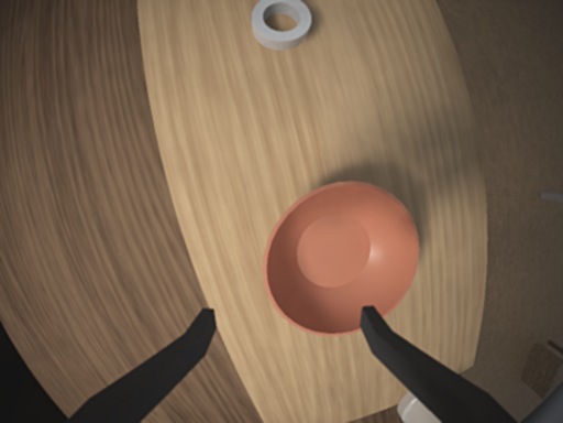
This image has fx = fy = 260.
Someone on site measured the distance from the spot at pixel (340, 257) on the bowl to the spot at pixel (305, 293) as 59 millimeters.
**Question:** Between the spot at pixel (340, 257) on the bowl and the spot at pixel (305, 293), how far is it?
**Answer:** 59 millimeters

